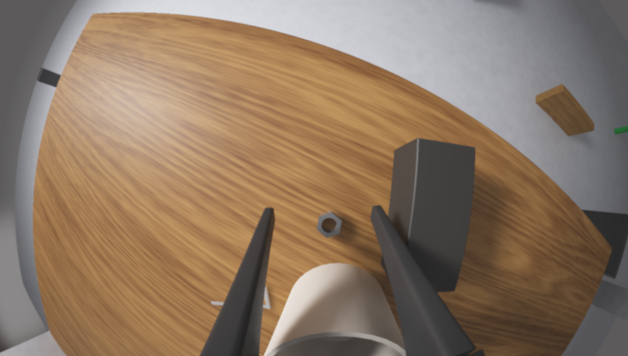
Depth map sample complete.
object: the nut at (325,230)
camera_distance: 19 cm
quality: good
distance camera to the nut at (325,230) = 19 cm
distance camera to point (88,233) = 22.7 cm
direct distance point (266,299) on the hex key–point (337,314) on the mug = 11.2 cm
